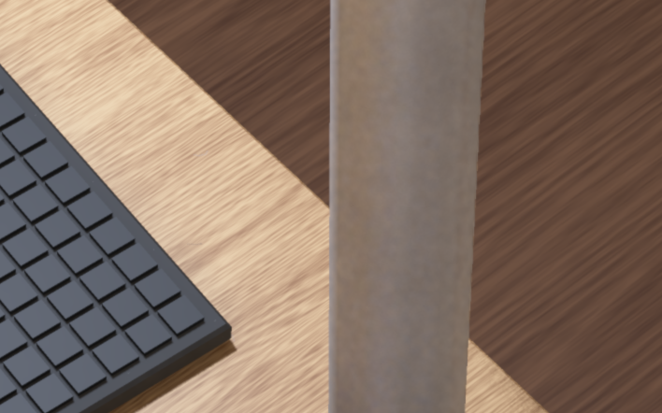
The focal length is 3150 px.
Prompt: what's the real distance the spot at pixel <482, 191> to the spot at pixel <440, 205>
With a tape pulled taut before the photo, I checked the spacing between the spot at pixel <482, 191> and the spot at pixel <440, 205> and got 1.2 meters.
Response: 1.2 meters

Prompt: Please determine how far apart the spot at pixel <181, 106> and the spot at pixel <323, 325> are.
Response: 0.132 meters

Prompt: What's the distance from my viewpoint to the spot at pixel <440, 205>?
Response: 1.018 meters

